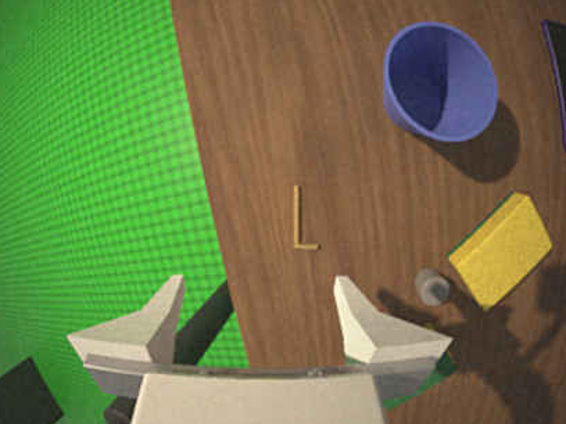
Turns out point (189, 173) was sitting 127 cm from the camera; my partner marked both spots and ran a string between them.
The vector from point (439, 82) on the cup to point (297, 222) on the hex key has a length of 21 cm.
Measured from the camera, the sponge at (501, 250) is 25 cm away.
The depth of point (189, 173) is 127 cm.
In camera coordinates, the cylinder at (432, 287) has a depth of 28 cm.
